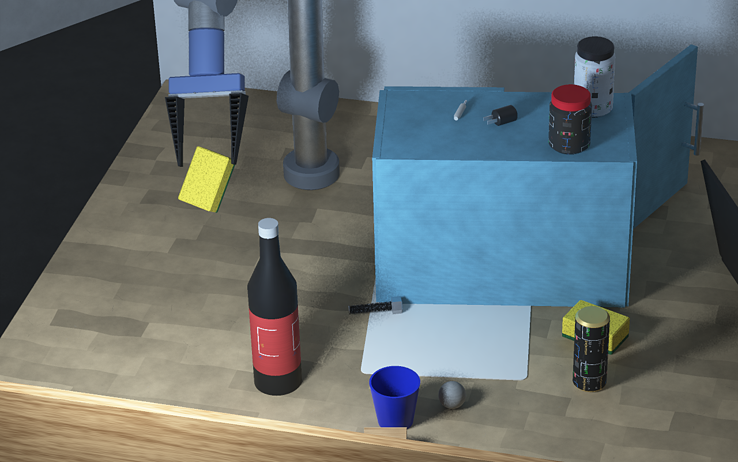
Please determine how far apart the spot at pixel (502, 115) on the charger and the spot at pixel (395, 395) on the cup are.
~0.49 meters
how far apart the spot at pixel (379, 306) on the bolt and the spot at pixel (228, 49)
~0.81 meters
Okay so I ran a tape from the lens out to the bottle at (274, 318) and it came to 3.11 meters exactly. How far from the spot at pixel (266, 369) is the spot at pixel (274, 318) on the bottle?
~0.1 meters
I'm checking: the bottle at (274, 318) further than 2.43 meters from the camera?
yes
